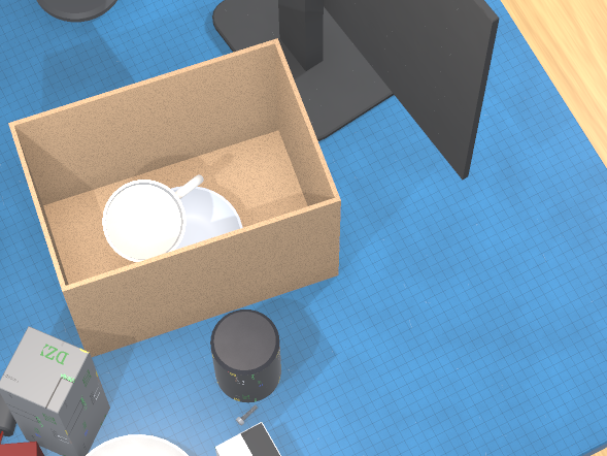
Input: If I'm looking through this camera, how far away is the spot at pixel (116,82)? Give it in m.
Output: 2.14
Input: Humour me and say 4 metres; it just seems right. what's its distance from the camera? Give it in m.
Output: 2.14
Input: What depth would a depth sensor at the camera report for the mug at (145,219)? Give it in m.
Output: 2.02
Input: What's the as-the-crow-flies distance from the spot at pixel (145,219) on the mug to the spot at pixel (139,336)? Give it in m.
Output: 0.13
